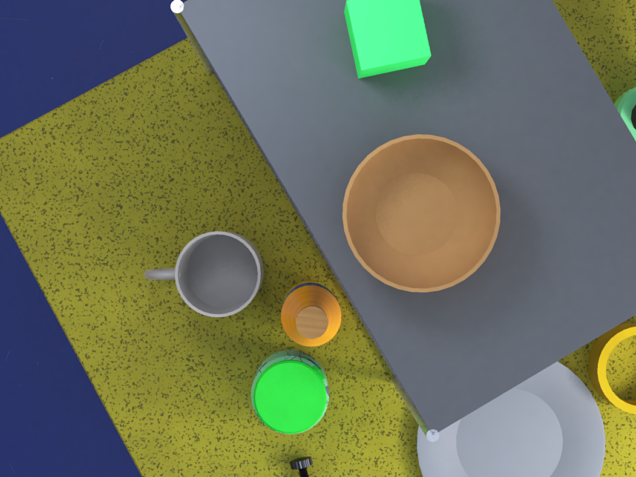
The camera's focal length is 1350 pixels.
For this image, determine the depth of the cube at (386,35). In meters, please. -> About 1.012 m
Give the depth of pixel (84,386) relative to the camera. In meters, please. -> About 2.161 m
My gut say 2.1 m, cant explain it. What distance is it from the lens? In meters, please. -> About 2.161 m
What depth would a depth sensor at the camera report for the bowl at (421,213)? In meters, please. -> About 1.062 m
